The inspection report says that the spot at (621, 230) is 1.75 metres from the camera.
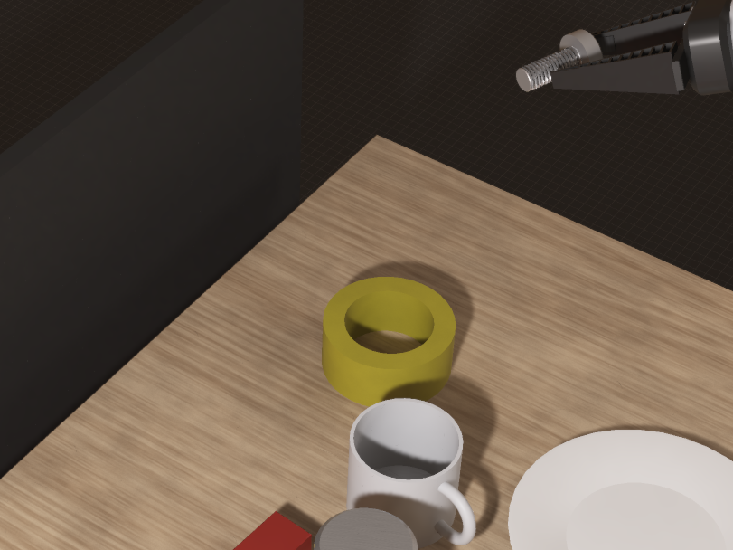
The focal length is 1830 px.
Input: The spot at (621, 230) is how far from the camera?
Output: 1.75 metres
